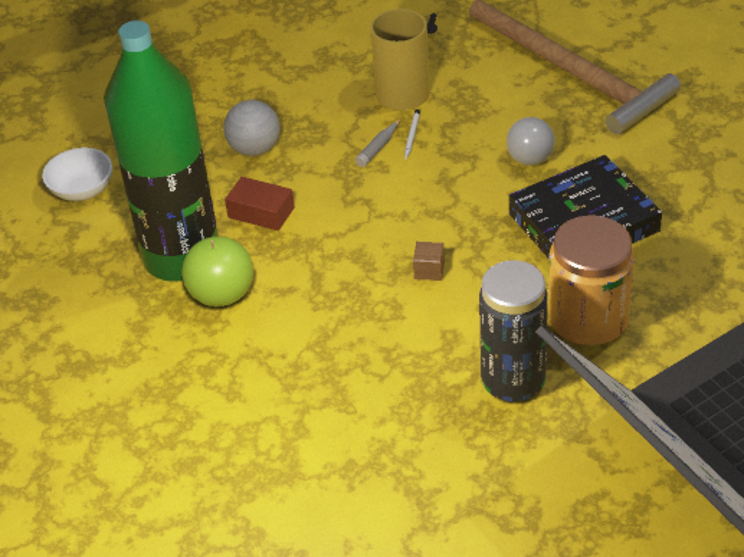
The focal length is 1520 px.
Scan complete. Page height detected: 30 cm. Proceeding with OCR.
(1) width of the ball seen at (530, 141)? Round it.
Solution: 5 cm
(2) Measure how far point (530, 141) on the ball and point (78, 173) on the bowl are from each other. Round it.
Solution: 54 cm
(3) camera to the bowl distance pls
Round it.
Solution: 180 cm
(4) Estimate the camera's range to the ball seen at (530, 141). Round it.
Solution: 175 cm
